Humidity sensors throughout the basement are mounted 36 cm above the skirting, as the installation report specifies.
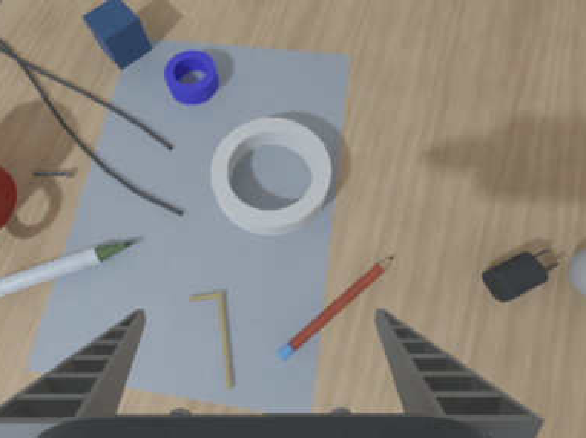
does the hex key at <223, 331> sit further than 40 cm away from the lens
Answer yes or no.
no

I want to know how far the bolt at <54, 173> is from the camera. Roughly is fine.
The camera is separated from the bolt at <54, 173> by 35 cm.

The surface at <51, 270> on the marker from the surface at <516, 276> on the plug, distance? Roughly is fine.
Measured point to point, the surface at <51, 270> on the marker and the surface at <516, 276> on the plug are 37 cm apart.

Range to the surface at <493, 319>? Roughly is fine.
The scene depth at the surface at <493, 319> is 32 cm.

